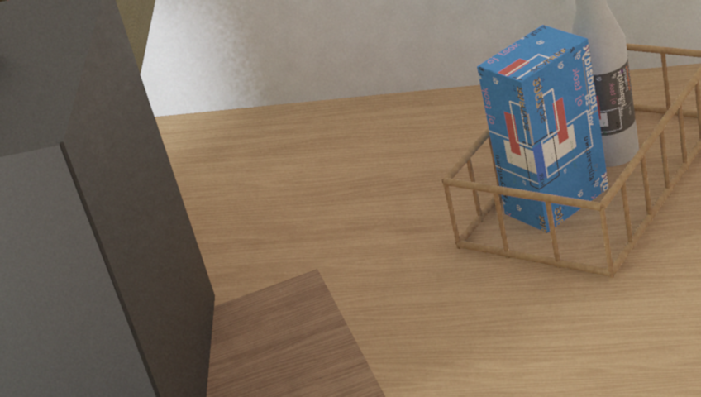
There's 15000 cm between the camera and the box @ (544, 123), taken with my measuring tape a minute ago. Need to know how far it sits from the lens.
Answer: 15000 cm can't be right. It looks like about 141.3 cm.
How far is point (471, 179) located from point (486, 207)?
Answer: around 5 cm
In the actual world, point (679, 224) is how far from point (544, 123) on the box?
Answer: around 17.1 cm
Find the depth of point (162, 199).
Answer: around 134.8 cm
